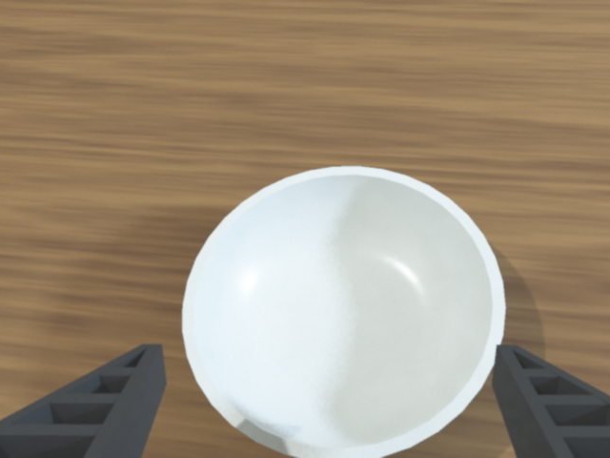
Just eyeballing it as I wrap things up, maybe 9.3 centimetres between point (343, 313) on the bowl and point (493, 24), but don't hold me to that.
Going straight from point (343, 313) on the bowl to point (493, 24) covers 13.4 centimetres.
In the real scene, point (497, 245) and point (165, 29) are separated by 16.5 centimetres, point to point.
